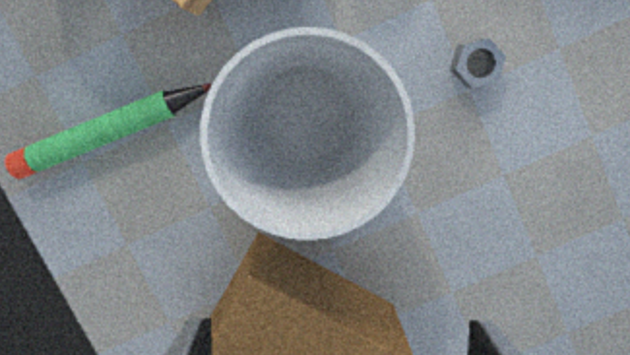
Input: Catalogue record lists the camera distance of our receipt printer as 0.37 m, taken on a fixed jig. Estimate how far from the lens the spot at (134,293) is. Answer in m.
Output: about 0.334 m
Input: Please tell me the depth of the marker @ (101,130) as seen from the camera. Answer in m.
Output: about 0.294 m
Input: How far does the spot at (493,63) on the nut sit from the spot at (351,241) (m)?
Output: about 0.138 m
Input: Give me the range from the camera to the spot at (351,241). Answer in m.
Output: about 0.331 m
